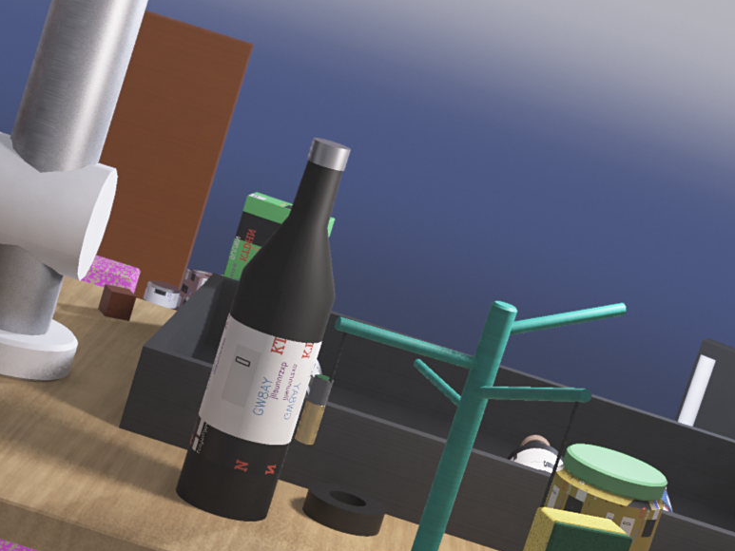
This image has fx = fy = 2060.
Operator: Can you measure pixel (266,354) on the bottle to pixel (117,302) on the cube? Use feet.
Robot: 1.9 ft
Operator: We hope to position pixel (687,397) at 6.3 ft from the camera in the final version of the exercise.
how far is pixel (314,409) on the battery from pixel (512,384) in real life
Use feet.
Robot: 2.1 ft
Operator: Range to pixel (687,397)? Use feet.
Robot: 11.9 ft
